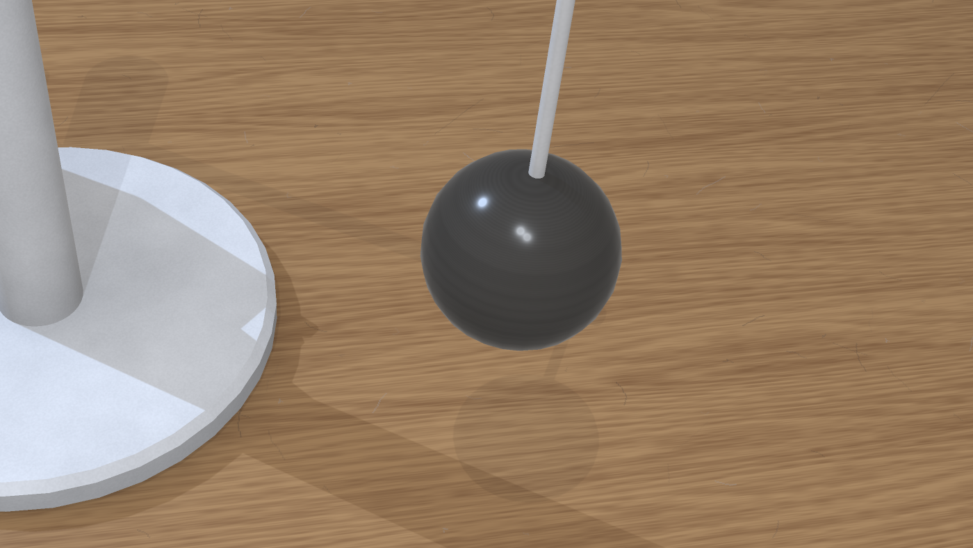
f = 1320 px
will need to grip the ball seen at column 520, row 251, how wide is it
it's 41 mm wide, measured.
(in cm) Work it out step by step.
True span ≈ 4.1 cm, as given
No estimate is needed, so the answer is 4.1 cm.
